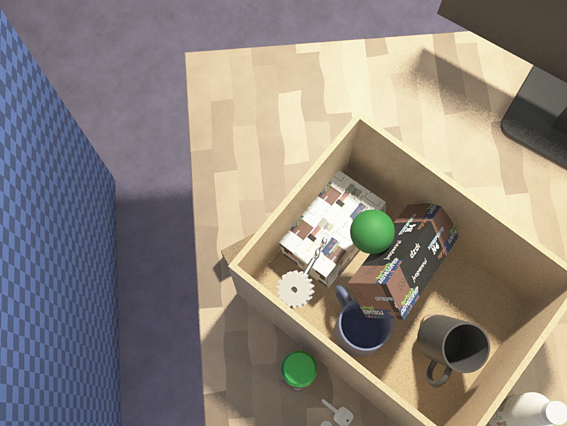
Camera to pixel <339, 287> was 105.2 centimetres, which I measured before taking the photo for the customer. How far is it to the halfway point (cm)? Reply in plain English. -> Going by the figure you gave, it's 52.6 centimetres.
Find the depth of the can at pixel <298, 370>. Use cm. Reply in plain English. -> The camera sees the can at pixel <298, 370> at a depth of 97.6 centimetres.
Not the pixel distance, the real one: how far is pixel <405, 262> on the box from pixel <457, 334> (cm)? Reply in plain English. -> Taking depth into account, pixel <405, 262> on the box and pixel <457, 334> are 18.2 centimetres apart.
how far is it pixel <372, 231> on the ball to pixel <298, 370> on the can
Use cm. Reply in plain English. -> Going straight from pixel <372, 231> on the ball to pixel <298, 370> on the can covers 20.7 centimetres.
